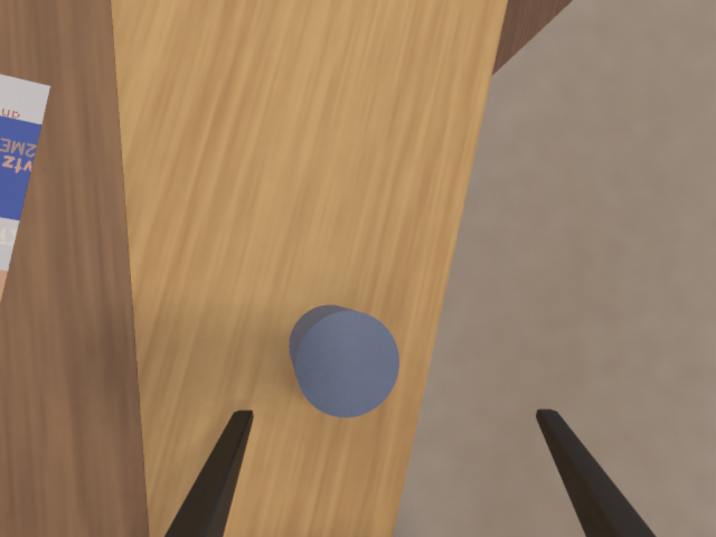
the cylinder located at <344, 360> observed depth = 12 cm
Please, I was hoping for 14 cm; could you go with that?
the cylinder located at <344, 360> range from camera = 12 cm
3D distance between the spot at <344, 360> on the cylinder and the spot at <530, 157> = 58 cm
